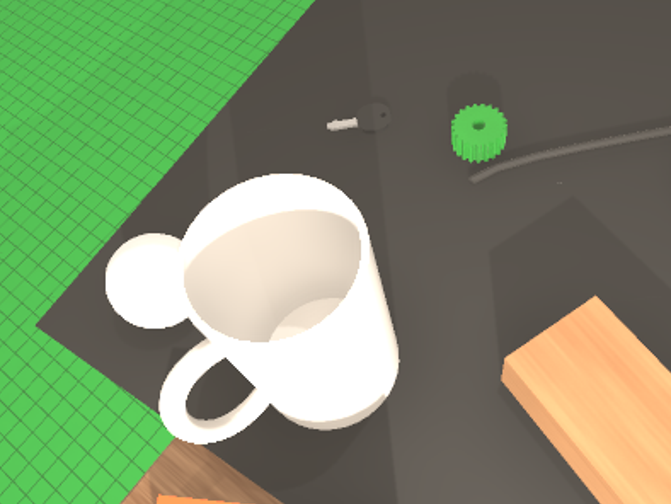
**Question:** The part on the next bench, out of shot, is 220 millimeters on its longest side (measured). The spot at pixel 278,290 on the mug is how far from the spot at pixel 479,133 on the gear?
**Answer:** 149 millimeters

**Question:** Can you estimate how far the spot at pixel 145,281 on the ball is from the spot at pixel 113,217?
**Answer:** 1170 millimeters

